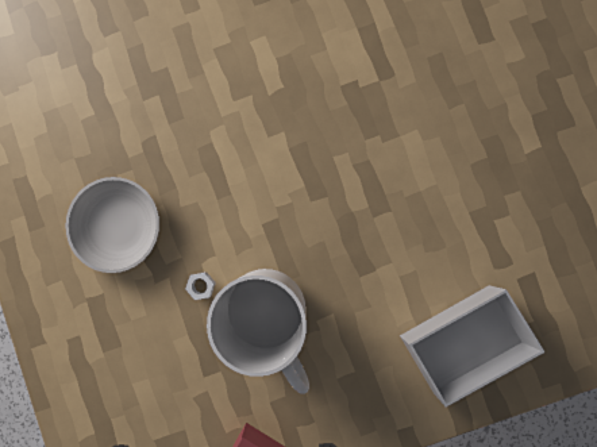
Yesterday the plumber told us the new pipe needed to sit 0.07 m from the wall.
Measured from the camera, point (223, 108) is 0.51 m away.
